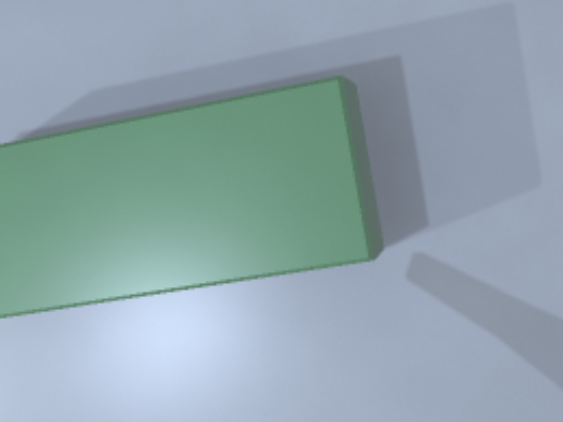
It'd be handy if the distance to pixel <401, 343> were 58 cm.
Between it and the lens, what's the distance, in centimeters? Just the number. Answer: 23.7
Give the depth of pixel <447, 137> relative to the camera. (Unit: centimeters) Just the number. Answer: 23
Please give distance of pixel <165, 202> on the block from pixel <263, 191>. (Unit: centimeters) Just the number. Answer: 2.9
